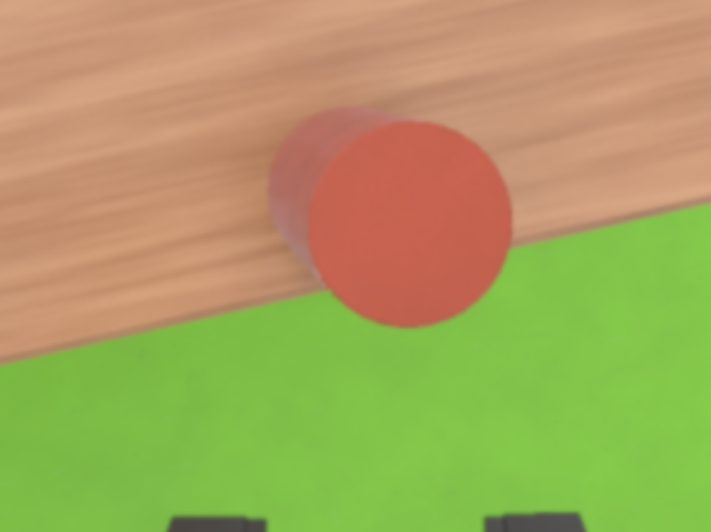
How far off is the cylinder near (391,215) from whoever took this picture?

approx. 23.1 cm

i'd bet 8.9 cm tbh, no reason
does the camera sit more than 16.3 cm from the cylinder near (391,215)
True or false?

true

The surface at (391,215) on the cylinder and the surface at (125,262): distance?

approx. 7.5 cm

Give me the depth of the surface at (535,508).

approx. 116 cm

